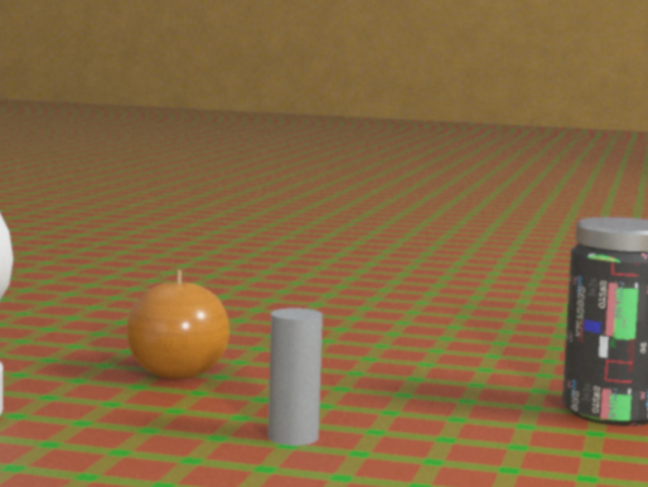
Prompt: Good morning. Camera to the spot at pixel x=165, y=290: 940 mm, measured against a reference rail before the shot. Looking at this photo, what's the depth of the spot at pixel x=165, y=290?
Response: 940 mm.

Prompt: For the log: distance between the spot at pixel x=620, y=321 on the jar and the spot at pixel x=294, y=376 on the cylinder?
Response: 219 mm.

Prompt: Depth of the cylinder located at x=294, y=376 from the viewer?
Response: 807 mm.

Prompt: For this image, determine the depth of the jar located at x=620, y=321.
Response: 856 mm.

